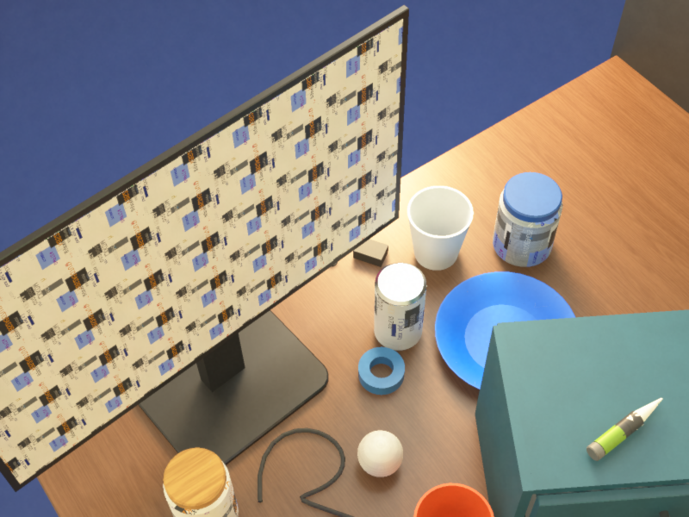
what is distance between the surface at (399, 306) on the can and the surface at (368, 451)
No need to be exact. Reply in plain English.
They're about 18 centimetres apart.
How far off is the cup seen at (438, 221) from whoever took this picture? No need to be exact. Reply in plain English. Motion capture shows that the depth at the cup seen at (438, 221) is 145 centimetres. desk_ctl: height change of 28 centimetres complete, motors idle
145 centimetres from the camera.
